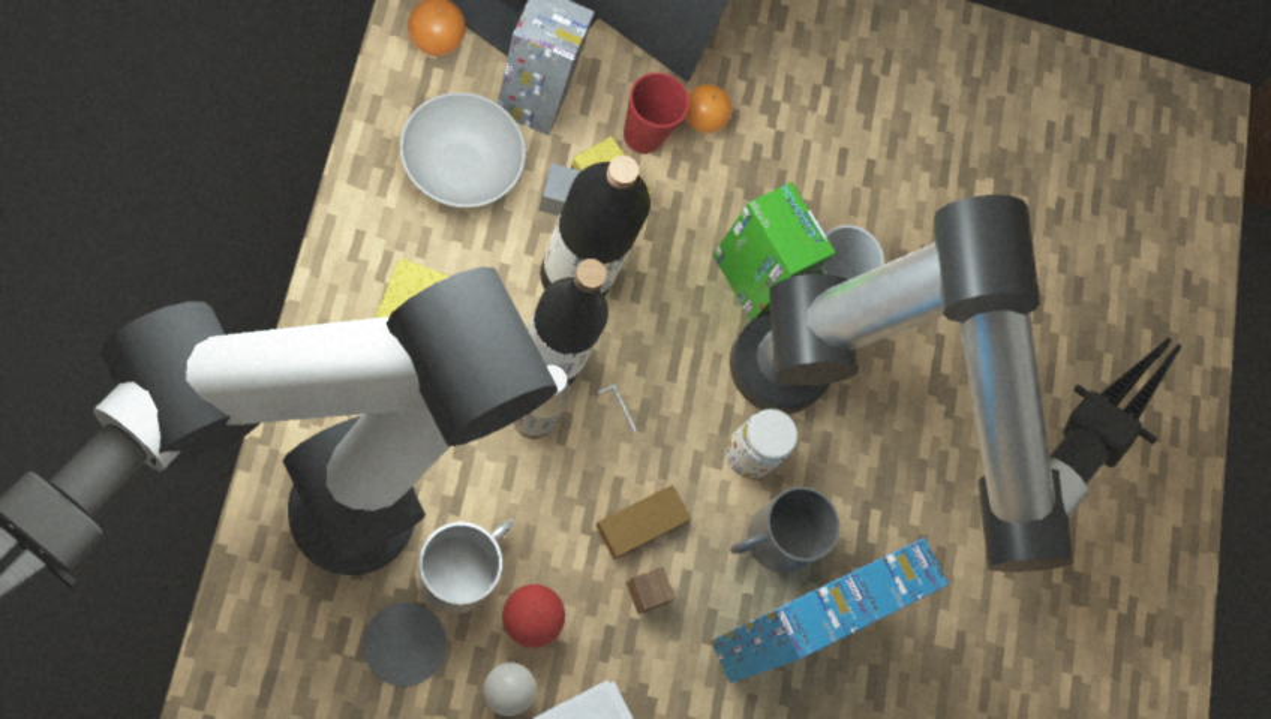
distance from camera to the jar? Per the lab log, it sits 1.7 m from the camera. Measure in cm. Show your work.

Distance = 170.0 cm (your figure)
So the depth is 170.0 cm.
